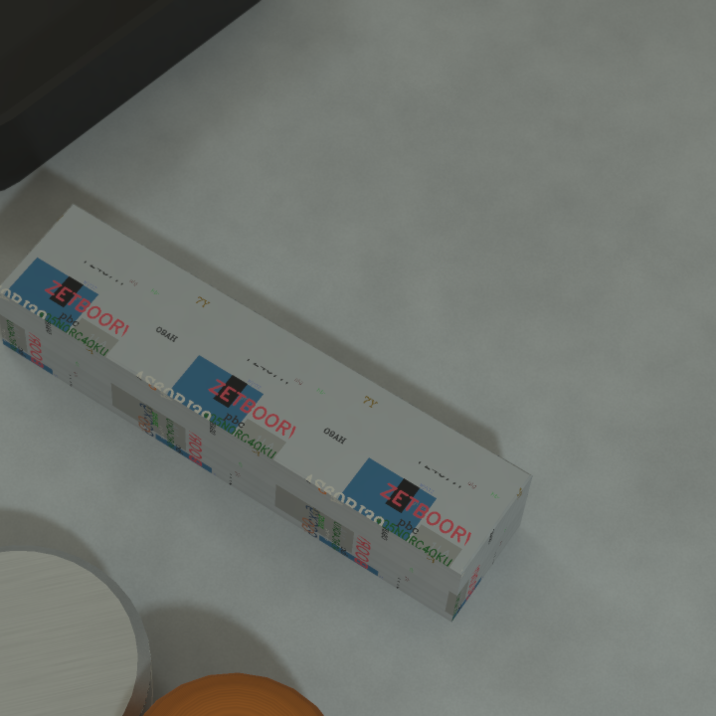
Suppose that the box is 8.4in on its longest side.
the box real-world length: 8.4in.
